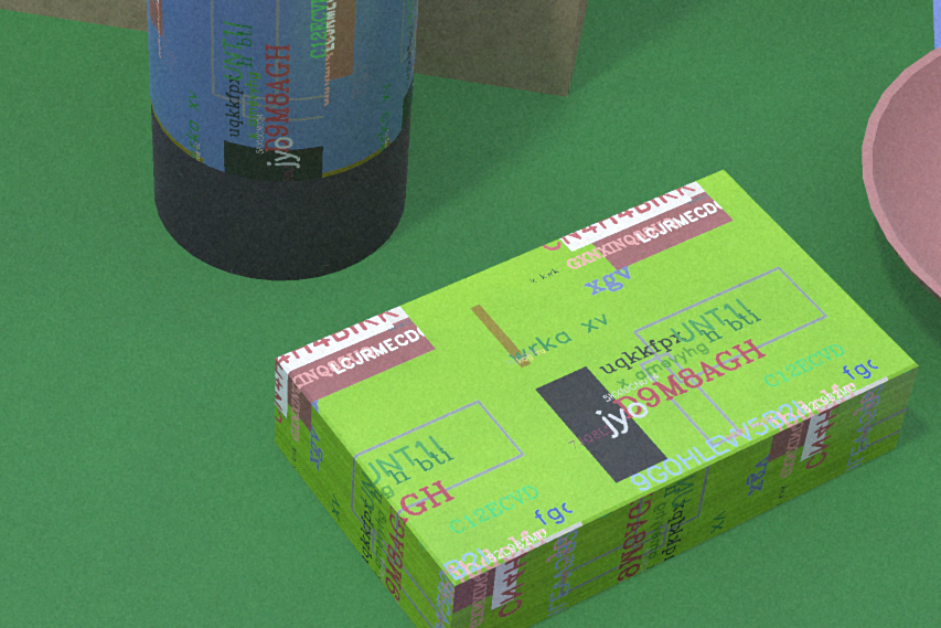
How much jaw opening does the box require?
9.4cm.
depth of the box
68.8cm.
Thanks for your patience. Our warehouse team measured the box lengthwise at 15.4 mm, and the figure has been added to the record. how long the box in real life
About 15.4cm, going by the photo. Is 15.4 mm a typo?
